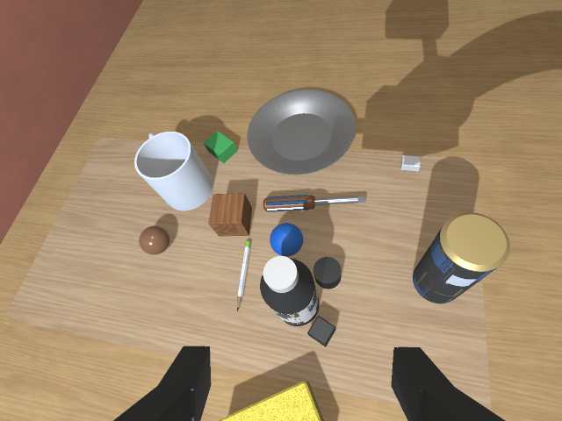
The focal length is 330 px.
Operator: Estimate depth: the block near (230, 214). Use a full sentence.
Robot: The camera sees the block near (230, 214) at a depth of 427 millimetres.
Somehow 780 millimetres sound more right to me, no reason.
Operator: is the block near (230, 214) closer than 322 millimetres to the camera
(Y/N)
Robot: N
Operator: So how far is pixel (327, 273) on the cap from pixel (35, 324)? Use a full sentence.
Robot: The distance from pixel (327, 273) on the cap to pixel (35, 324) is 400 millimetres.
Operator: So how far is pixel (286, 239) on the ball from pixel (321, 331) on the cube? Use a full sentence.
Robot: Measured in 3D, the distance from pixel (286, 239) on the ball to pixel (321, 331) on the cube is 111 millimetres.
